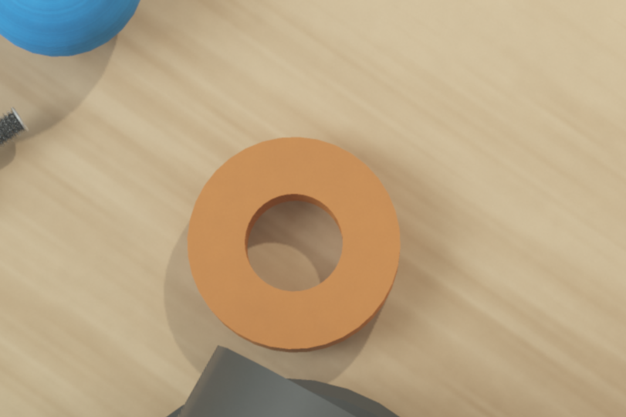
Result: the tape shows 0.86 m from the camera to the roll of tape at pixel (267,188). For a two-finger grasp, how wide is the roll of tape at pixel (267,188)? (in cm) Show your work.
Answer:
Distance ~ 86.0 cm (given)
Edge pixels: (188, 230), (398, 258)
Span in pixels = sqrt((398 - 188)**2 + (258 - 230)**2) = 212 px
Focal length ~ 2640 px
Actual span = distance * span in pixels / focal length = 86.0 * 212 / 2640 = 6.9 cm
